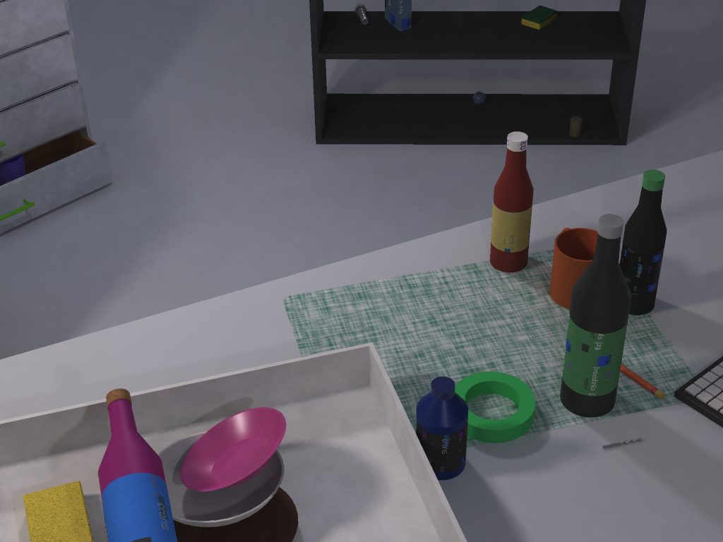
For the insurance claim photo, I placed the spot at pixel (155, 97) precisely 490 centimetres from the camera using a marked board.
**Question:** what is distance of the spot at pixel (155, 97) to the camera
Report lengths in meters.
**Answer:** 4.9 m

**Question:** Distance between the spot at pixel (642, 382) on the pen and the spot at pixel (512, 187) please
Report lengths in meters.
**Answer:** around 0.47 m

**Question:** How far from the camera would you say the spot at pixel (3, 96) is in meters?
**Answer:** around 4.05 m

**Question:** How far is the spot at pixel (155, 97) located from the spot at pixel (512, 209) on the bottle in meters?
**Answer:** around 2.78 m

